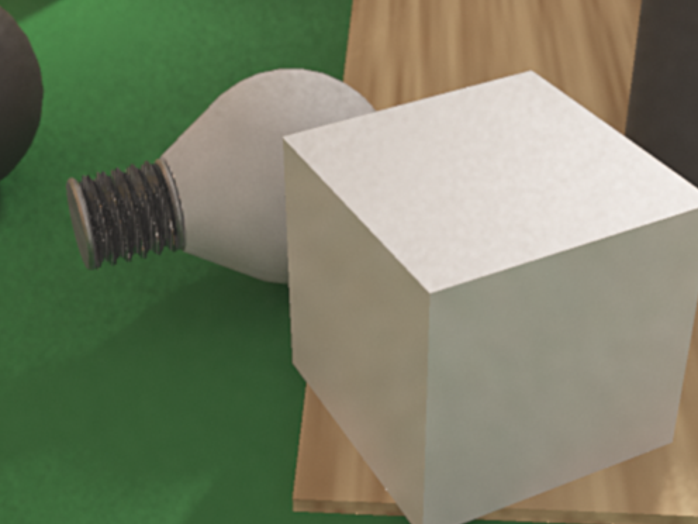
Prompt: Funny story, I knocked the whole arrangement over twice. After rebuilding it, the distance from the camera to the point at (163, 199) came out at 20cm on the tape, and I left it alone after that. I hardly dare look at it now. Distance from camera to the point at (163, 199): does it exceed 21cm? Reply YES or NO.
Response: NO

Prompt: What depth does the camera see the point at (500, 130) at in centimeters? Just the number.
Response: 17.8

